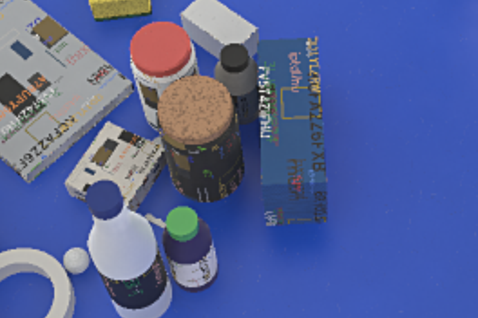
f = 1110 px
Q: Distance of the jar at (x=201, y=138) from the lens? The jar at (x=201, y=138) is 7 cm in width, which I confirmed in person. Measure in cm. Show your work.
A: True size ≈ 7.0 cm (as stated)
Opposite edges: (163, 146), (238, 131)
Size in pixels = sqrt((238 - 163)^2 + (146 - 131)^2) = 76 px
Distance from the camera = focal length * true size / size in pixels = 1110 * 7.0 / 76 = 102.2 cm
